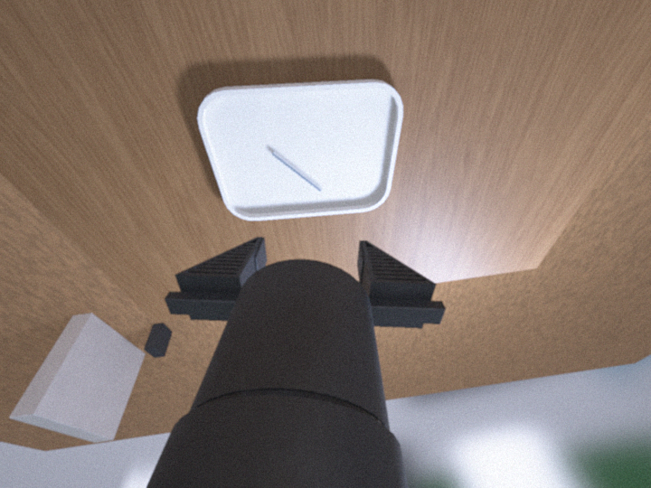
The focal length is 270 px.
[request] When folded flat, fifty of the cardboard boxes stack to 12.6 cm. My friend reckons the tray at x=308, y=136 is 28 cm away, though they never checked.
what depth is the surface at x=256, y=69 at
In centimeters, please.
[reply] 24.6 cm
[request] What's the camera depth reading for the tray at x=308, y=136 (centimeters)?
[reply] 29.1 cm
